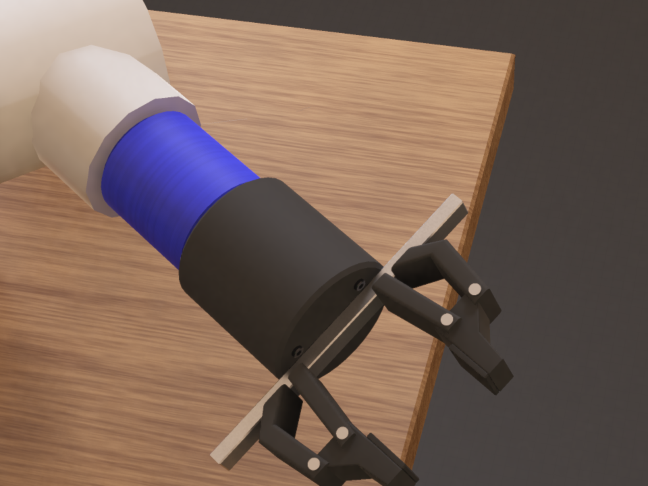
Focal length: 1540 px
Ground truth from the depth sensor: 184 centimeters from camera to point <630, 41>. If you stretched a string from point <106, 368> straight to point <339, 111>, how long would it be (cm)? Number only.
20
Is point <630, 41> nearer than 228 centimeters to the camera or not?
Yes.
